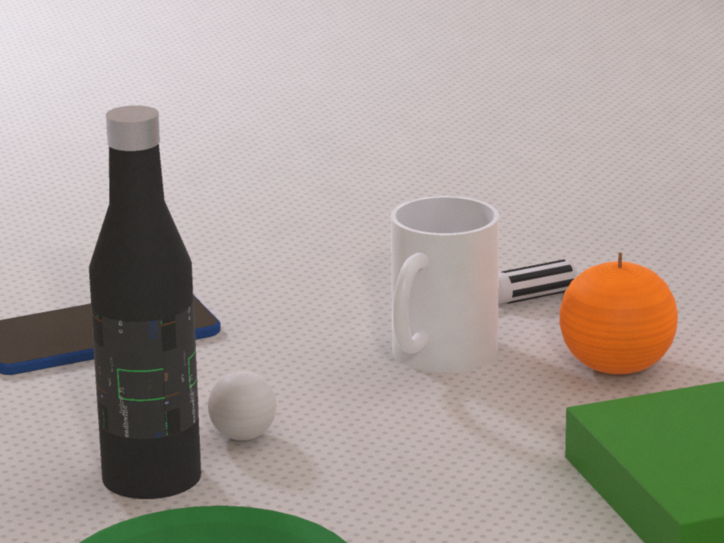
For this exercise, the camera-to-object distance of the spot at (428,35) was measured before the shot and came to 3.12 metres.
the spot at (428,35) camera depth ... 3.12 metres.
